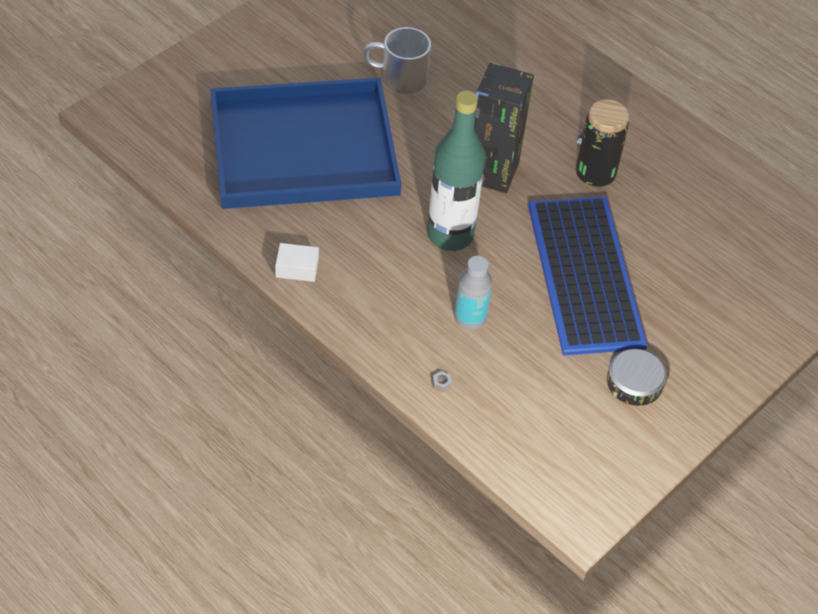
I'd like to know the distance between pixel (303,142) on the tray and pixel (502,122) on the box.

About 0.36 m apart.

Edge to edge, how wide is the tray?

Around 0.29 m, I'd say.

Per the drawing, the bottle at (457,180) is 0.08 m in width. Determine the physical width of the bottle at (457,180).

It's 0.08 m.

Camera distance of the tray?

2.71 m from the camera.

